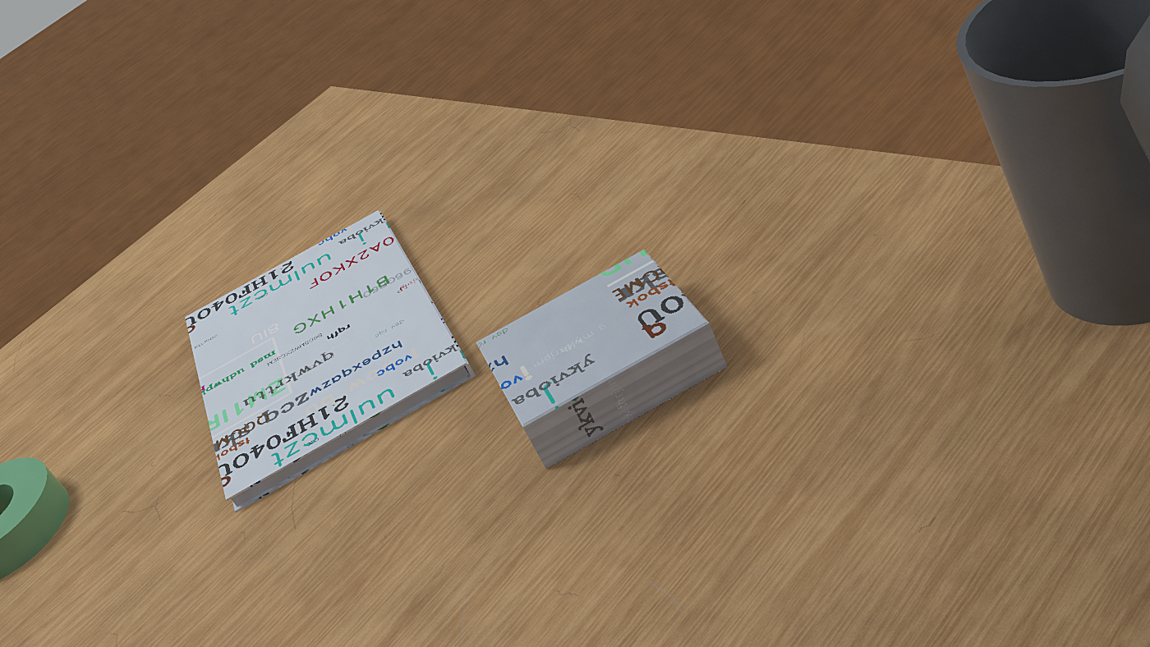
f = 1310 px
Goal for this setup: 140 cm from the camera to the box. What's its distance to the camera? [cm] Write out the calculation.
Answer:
Physical size ≈ 8.6 cm
Edge pixels: (511, 405), (692, 304)
Size in the image = √((692 - 511)² + (405 - 304)²) = 207 px
Depth = focal length × physical size / size in the image = 1310 × 8.6 / 207 = 54.4 cm
